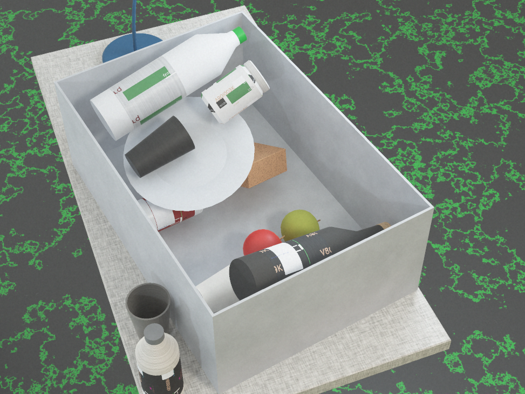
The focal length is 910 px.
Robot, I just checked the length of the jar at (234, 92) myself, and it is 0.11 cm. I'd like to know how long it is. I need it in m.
It looks closer to 0.11 metres, so I'd double-check that 0.11 cm.
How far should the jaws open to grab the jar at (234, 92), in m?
0.07 metres
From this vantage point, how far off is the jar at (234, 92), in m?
1.64 metres
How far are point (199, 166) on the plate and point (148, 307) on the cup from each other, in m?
0.28 metres
